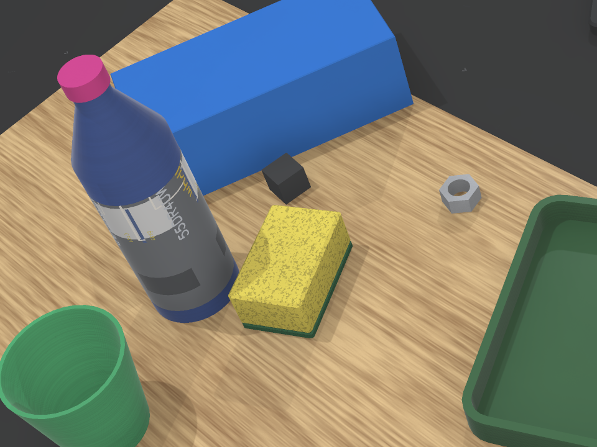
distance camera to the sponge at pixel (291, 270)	84.5 centimetres
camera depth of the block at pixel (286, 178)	93 centimetres
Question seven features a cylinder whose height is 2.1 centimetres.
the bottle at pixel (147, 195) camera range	79.5 centimetres
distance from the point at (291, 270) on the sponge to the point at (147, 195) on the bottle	11.8 centimetres
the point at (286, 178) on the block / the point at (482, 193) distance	15 centimetres
